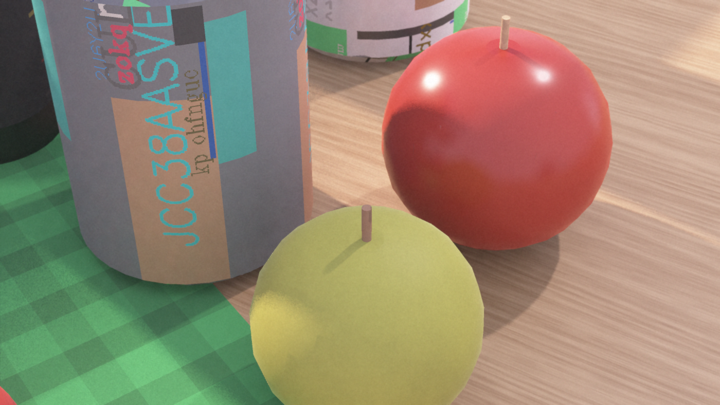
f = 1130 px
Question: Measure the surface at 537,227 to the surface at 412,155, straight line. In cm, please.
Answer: 4.3 cm

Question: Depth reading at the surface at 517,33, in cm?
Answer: 34.6 cm

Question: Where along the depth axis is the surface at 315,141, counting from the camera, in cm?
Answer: 41.4 cm

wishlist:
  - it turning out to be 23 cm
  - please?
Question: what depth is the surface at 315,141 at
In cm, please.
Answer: 41.4 cm

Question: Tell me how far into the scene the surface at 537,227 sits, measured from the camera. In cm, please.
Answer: 33.8 cm

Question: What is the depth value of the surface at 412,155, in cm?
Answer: 33.6 cm

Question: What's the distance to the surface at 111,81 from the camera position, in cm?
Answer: 30.2 cm

